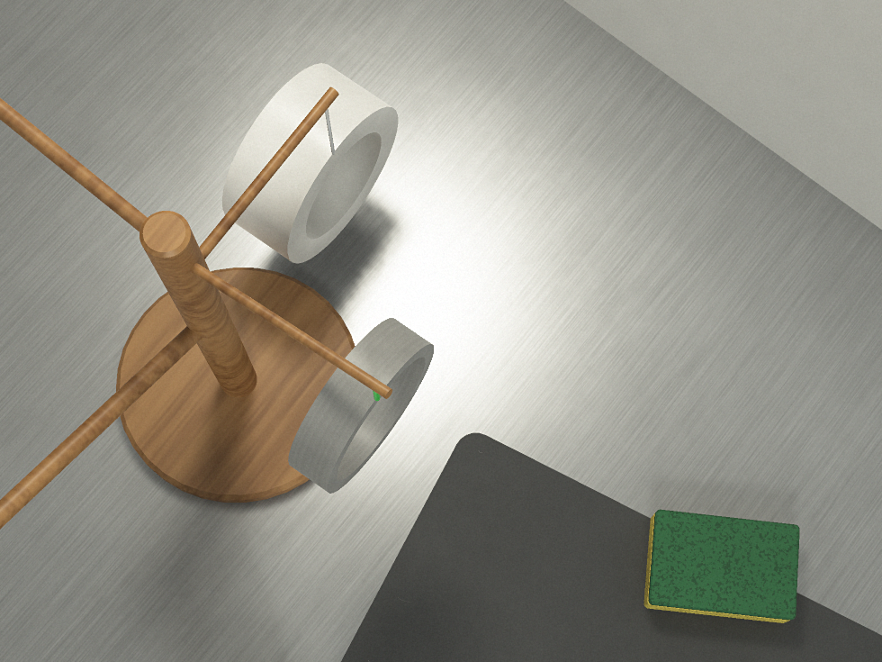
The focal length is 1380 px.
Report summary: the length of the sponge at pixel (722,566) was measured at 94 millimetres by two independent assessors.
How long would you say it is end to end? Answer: 94 millimetres.
